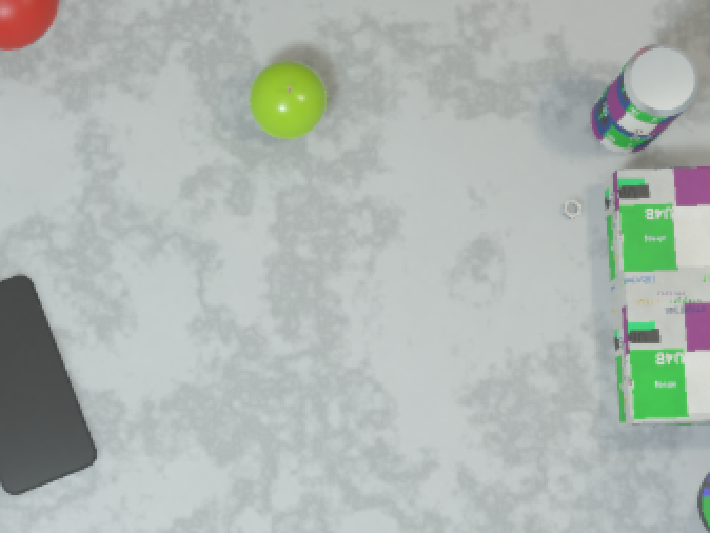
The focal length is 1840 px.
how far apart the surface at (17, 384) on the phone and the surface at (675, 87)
0.53 m.
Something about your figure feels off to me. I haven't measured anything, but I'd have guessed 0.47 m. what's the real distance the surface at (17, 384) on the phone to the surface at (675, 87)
0.53 m.
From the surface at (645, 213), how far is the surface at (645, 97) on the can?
0.11 m.
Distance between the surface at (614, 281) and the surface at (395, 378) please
0.18 m.
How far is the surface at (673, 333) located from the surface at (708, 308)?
0.03 m.
